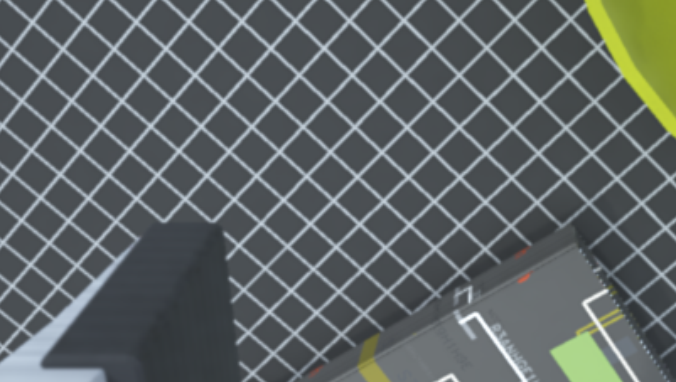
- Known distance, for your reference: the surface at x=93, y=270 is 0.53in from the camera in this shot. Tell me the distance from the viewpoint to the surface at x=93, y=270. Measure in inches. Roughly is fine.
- I think there's been a mix-up: it looks like 11in, not 0.53in.
